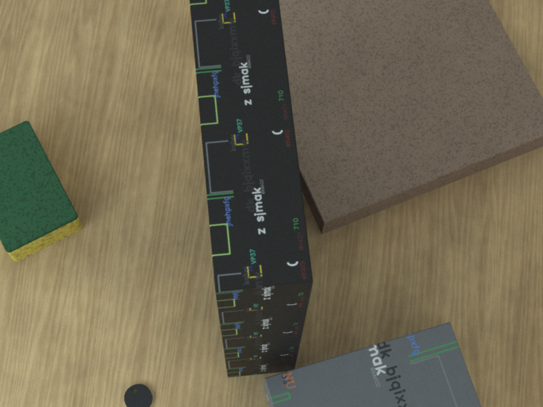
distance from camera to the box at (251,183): 61 cm
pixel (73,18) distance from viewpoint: 97.5 cm
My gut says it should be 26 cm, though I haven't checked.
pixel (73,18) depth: 97.5 cm
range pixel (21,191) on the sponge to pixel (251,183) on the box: 33.7 cm
